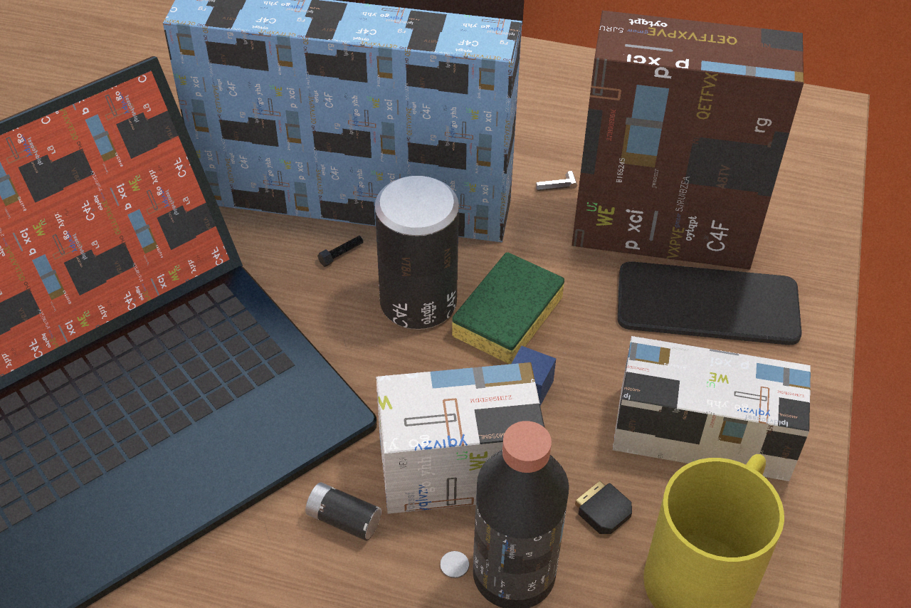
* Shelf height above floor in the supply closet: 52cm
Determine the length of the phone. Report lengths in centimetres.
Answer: 15.3cm.
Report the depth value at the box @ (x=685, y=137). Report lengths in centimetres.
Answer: 98.3cm.
